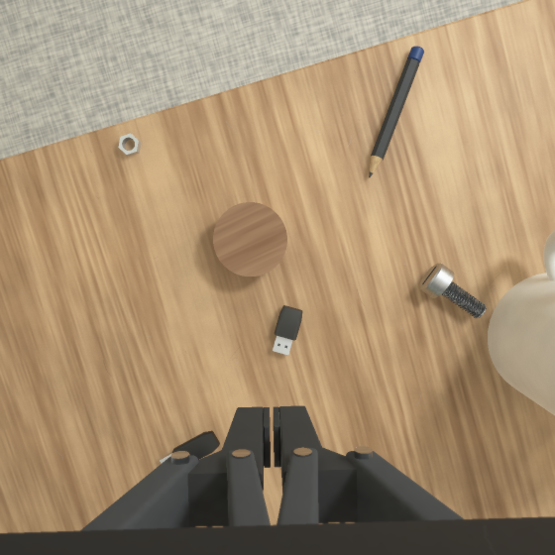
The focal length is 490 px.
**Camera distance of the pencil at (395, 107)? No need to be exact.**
The camera is separated from the pencil at (395, 107) by 33cm.

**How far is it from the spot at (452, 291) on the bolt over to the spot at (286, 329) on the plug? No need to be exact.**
The direct distance between the spot at (452, 291) on the bolt and the spot at (286, 329) on the plug works out to 12cm.

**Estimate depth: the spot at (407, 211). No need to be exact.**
Seen from the camera, the spot at (407, 211) lies at a depth of 34cm.

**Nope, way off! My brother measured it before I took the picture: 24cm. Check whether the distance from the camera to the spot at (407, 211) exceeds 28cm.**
nope

